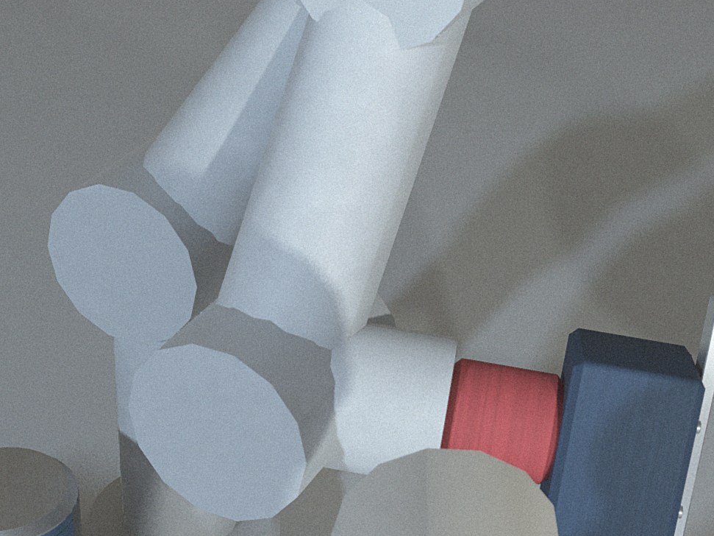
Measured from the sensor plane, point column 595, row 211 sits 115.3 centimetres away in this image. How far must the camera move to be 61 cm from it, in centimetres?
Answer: 54.3 cm
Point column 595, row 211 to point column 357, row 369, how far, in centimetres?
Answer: 62 cm
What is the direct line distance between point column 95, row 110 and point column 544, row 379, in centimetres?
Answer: 78.8 cm
